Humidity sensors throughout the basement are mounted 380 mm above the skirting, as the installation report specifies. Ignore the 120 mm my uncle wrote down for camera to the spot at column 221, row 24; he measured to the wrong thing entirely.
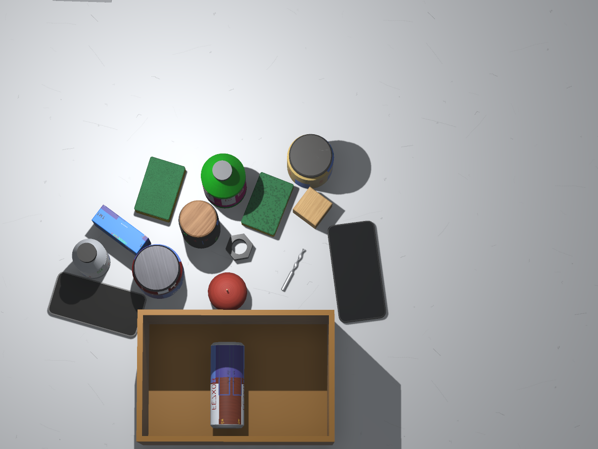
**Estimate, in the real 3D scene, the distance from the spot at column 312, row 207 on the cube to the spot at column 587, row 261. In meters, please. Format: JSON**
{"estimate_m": 0.45}

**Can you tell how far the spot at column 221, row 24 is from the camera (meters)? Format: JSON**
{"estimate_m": 3.81}

